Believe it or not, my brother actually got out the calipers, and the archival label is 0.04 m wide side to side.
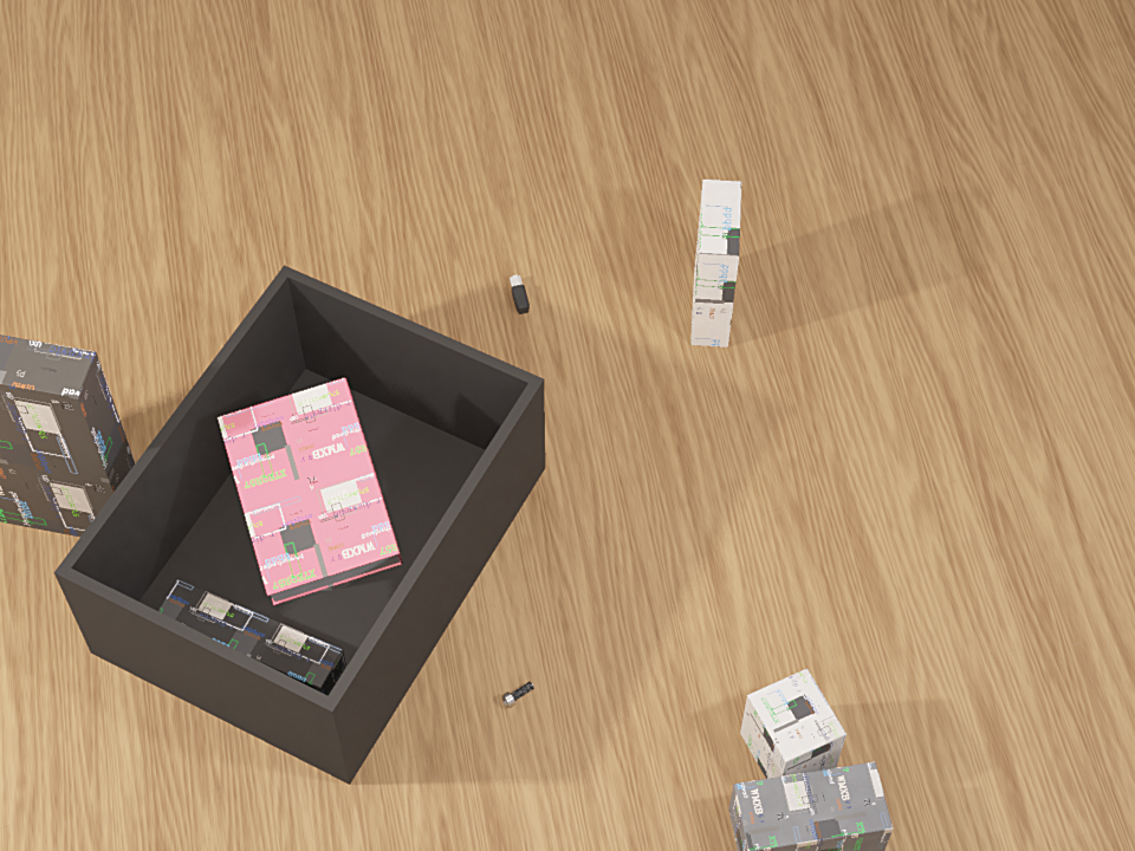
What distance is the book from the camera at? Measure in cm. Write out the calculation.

Real size ≈ 12.9 cm
Endpoints: (244, 511), (374, 471)
Size in pixels = √((374 - 244)² + (511 - 471)²) = 136 px
Focal length ≈ 1990 px
Depth = focal length · real size / size in pixels = 1990 · 12.9 / 136 = 188.8 cm
